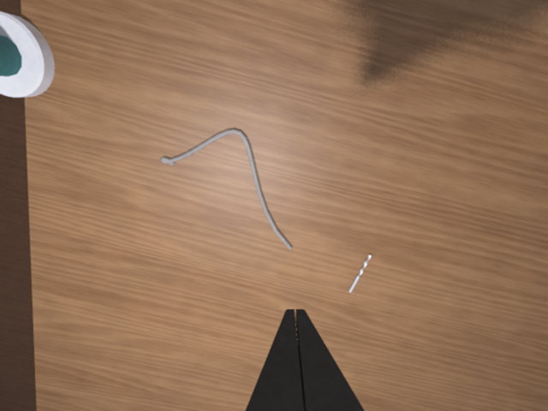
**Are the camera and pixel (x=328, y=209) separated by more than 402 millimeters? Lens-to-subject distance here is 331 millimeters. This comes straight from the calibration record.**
No.

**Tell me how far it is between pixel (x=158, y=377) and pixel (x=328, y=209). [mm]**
Approximately 349 millimeters.

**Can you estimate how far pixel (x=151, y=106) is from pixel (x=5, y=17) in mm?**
Approximately 133 millimeters.

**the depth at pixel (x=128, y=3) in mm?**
Approximately 265 millimeters.

